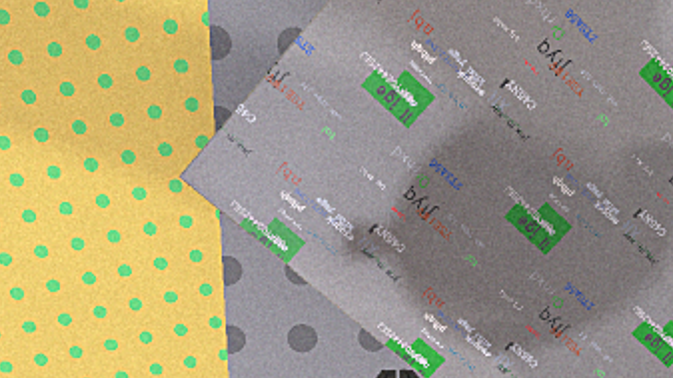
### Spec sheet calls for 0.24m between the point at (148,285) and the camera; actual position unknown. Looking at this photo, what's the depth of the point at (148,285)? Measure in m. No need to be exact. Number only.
0.25

